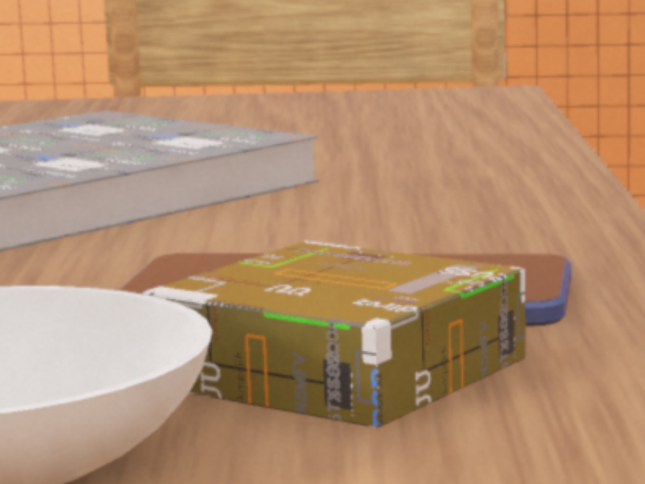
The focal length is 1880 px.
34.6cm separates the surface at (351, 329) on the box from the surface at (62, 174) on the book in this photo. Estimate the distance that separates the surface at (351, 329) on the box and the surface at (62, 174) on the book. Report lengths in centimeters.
34.6cm

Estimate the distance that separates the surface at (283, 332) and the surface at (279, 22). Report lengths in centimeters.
167.6cm

